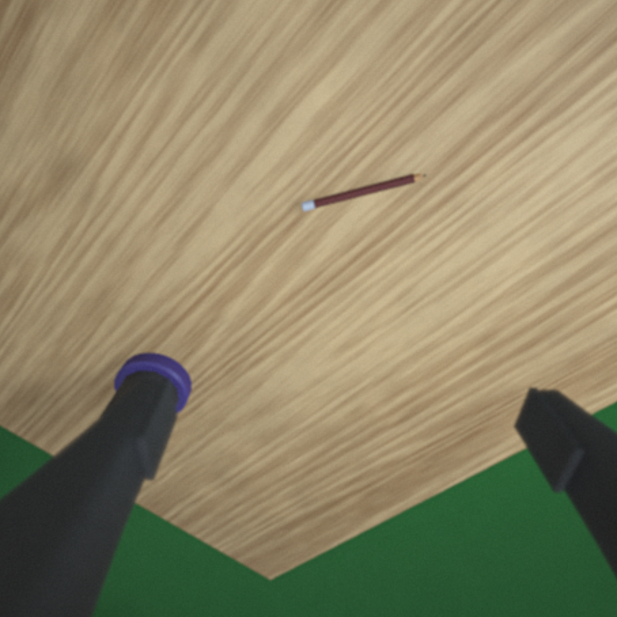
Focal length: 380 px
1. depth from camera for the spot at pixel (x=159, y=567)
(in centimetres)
197.2 cm.
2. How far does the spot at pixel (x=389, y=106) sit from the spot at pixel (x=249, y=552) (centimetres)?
69.5 cm.
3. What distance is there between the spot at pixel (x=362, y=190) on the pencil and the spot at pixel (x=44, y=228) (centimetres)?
32.3 cm.
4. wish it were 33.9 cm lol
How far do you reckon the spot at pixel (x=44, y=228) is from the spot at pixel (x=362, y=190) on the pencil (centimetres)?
32.3 cm.
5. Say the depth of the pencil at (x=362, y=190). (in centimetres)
34.1 cm.
